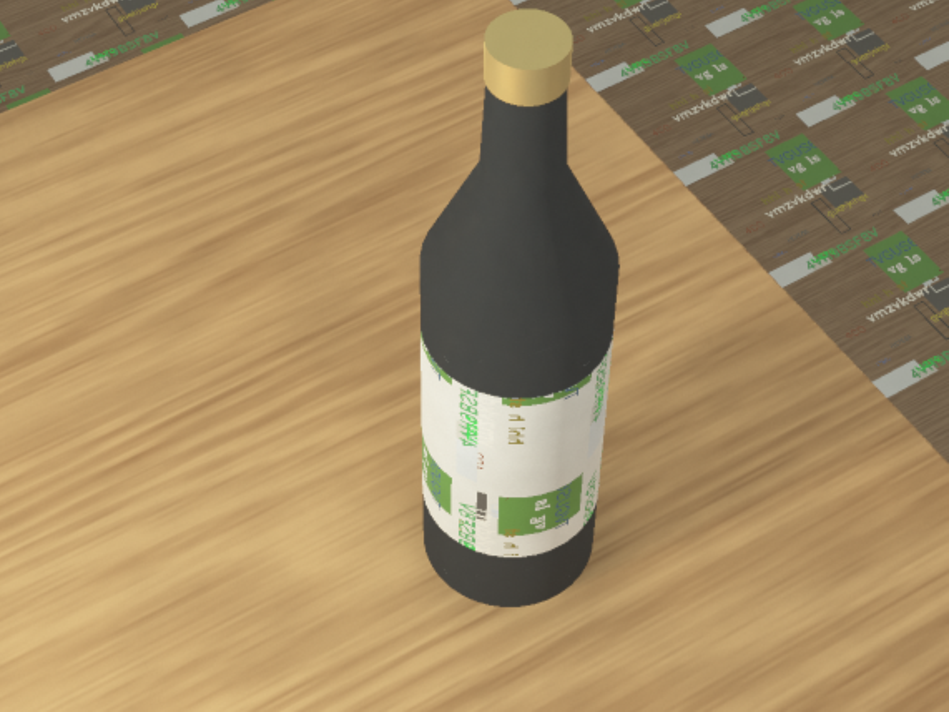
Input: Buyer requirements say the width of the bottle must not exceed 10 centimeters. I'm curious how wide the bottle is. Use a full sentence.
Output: The physical width of the bottle comes out to 7.4 centimeters.
